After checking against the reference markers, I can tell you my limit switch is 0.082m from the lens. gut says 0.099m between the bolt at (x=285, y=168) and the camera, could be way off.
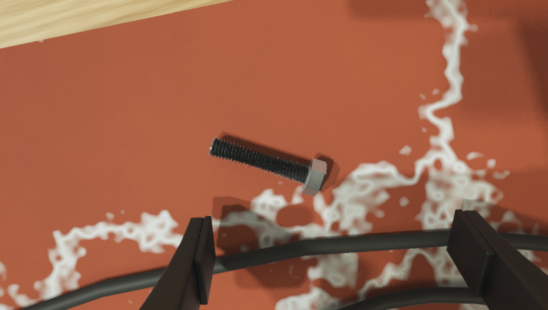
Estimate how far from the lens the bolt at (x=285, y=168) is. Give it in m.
0.115m
